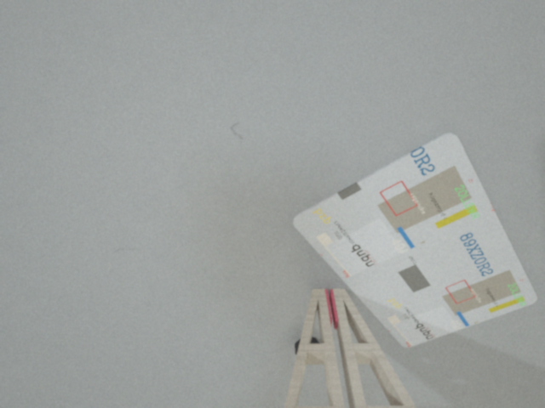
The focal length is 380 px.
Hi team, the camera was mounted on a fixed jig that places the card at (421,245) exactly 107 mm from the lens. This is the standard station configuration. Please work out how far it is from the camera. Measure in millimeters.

107 mm

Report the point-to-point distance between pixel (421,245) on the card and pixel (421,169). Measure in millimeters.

25 mm

